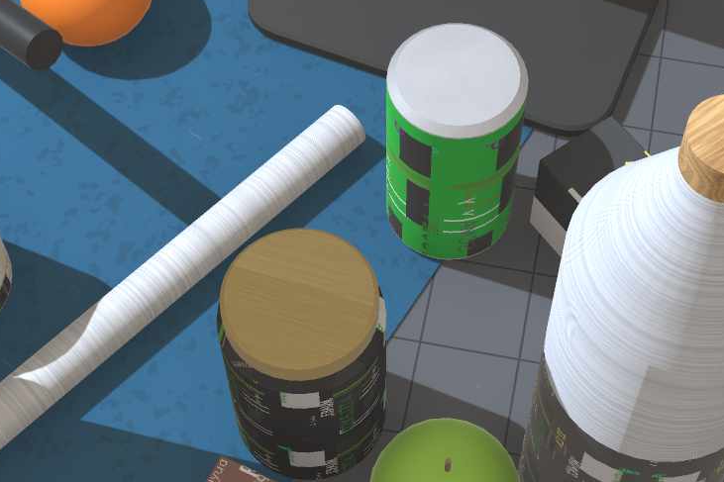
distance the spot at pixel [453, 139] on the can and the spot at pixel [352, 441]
about 14.7 cm

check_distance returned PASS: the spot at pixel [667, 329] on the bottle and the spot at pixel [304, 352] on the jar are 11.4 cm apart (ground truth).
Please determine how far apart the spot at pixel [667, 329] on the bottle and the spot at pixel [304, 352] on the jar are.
11.4 cm

